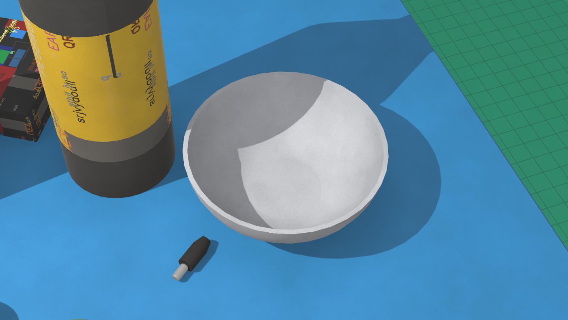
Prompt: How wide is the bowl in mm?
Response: About 129 mm across.

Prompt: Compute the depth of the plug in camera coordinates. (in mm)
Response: Looks like 534 mm.

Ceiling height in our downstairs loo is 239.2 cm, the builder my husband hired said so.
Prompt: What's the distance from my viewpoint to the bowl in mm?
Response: The bowl sits about 592 mm away.

